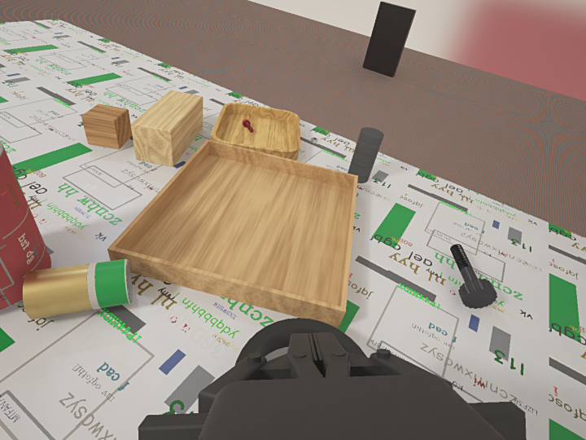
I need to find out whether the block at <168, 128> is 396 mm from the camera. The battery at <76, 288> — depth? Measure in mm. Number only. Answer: 229
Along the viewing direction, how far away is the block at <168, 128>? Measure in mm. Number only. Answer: 379
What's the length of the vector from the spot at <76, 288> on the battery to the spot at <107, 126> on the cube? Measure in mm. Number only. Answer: 238
